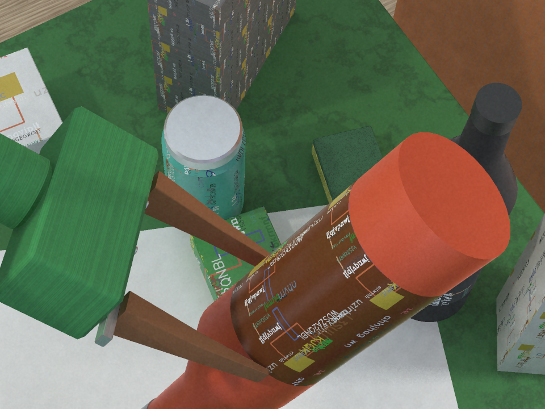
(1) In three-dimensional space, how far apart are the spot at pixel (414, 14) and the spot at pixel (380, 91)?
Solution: About 422 mm.
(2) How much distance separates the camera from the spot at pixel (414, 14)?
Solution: About 1497 mm.
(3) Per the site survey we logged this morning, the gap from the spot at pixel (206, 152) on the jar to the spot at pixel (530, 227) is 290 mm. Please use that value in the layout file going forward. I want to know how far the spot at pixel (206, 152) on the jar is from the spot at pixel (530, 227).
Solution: 290 mm.
